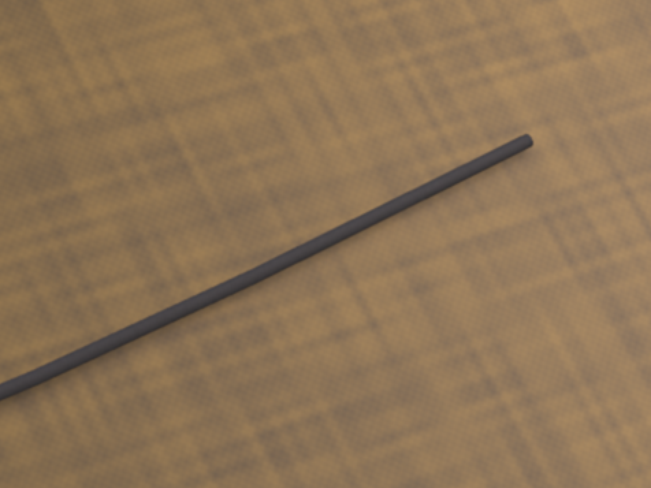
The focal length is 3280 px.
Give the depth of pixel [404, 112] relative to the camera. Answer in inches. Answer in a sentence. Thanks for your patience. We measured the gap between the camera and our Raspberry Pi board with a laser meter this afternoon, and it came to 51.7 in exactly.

The camera is separated from pixel [404, 112] by 28 in.

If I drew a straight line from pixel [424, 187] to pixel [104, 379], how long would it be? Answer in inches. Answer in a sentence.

The straight-line distance between pixel [424, 187] and pixel [104, 379] is 3.5 in.

